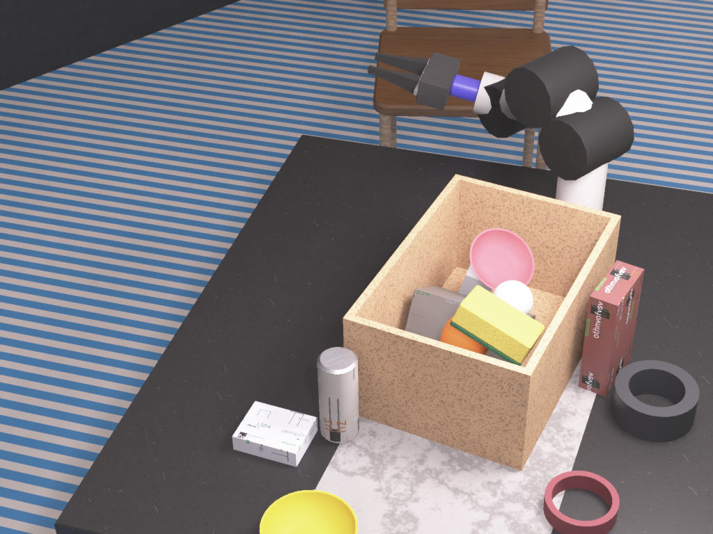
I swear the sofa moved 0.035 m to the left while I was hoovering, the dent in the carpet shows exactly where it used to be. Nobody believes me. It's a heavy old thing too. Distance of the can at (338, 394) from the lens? About 1.62 m
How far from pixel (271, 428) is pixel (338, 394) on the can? About 0.12 m
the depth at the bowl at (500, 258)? About 1.82 m
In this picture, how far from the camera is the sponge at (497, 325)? About 1.6 m
